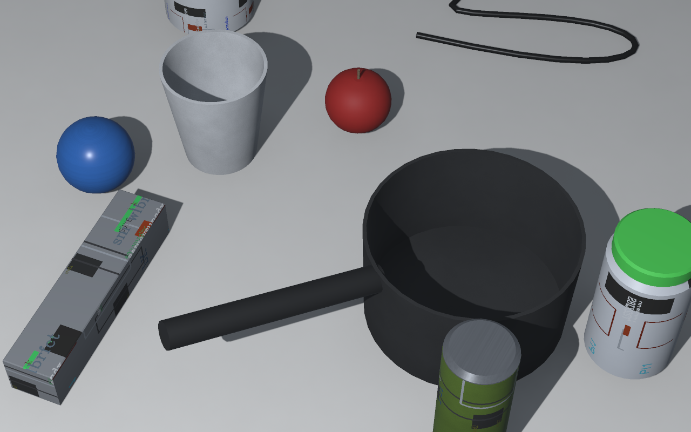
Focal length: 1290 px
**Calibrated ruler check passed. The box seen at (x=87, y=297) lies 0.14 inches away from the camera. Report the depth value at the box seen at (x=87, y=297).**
About 39.8 inches, going by the photo. Is 0.14 inches a typo?

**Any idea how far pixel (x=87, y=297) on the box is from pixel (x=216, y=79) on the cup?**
Approximately 9.7 inches

